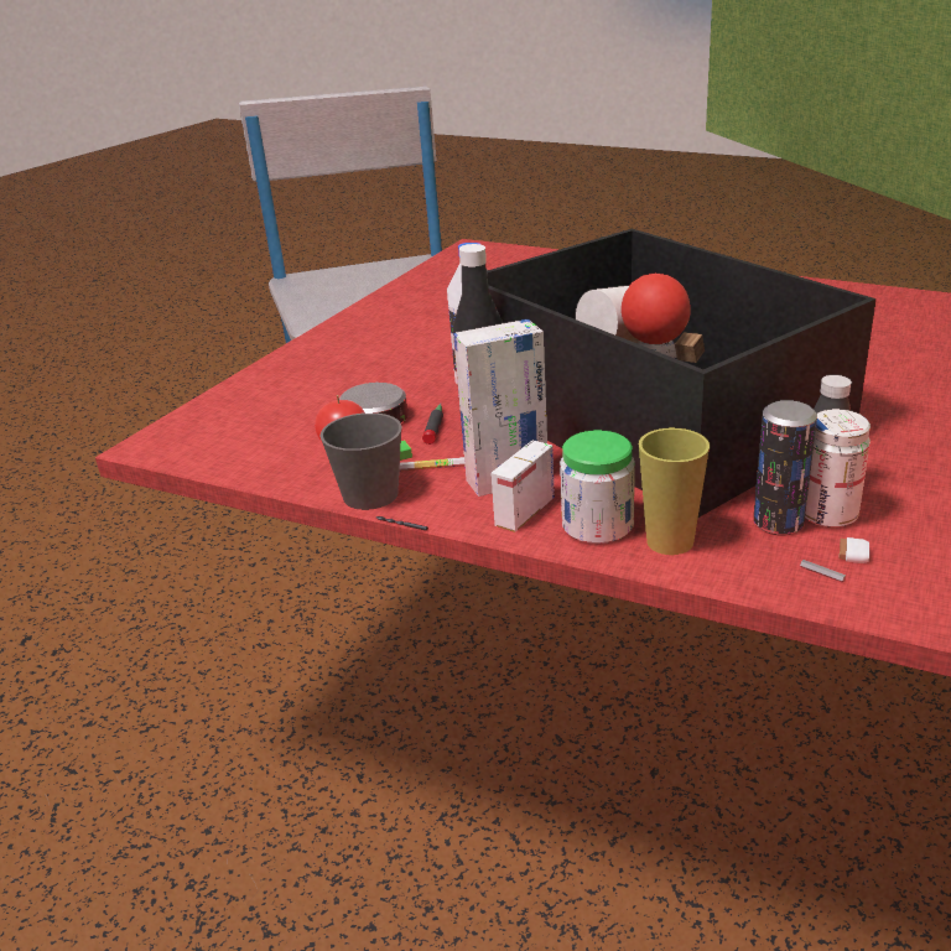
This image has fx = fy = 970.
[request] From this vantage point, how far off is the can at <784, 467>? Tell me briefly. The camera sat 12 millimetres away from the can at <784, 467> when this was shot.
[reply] 12 millimetres can't be right. It looks like about 963 millimetres.
